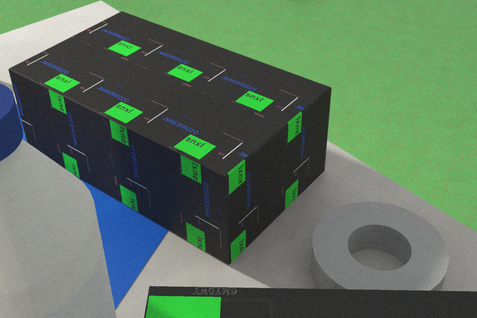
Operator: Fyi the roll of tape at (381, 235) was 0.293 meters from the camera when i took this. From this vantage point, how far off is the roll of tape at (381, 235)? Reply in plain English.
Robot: The roll of tape at (381, 235) sits 0.293 meters from the camera.
